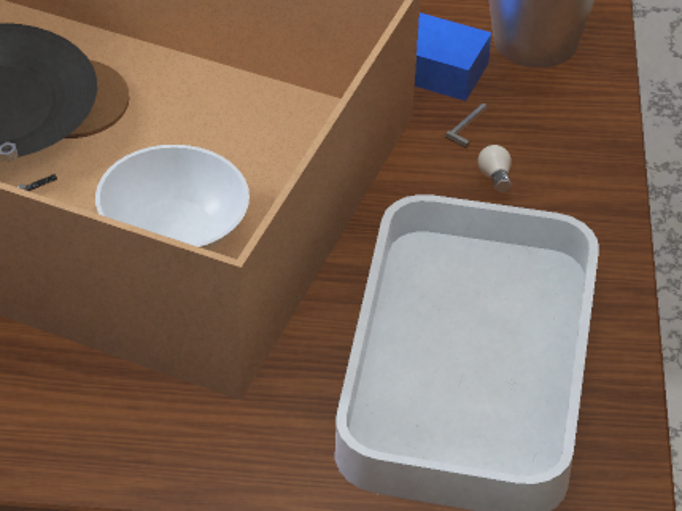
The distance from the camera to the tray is 1.42 meters.
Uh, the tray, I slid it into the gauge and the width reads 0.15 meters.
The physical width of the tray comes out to 0.15 meters.
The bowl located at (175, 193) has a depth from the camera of 1.57 meters.
